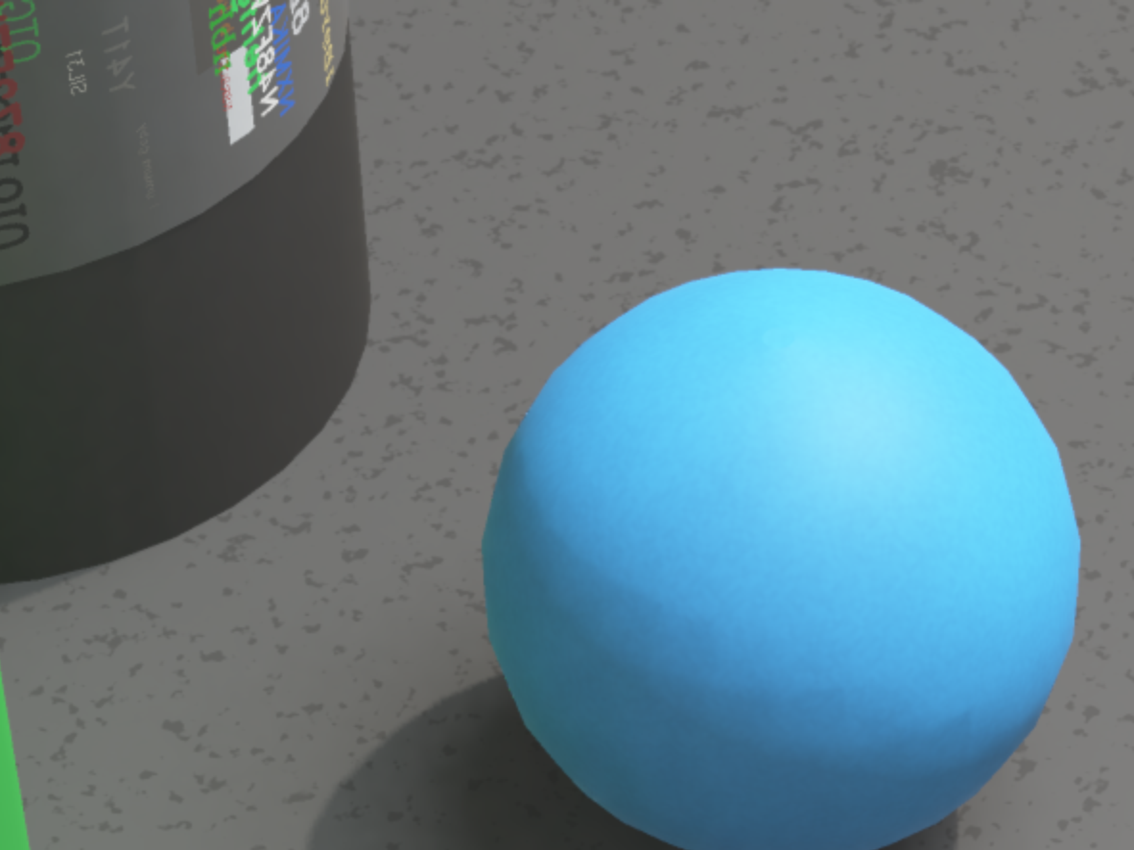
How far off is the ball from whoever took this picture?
40.7 cm
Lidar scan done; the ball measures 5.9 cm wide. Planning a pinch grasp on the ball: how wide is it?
5.9 cm
